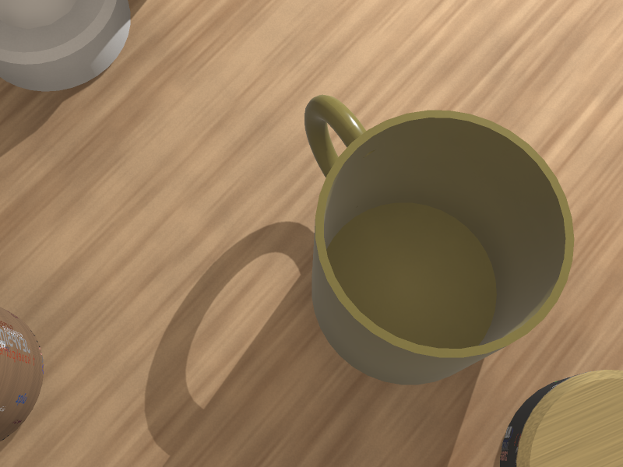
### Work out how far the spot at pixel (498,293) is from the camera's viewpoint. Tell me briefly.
34.3 cm.

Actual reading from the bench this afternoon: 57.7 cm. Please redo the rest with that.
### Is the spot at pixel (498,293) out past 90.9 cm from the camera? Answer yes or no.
No

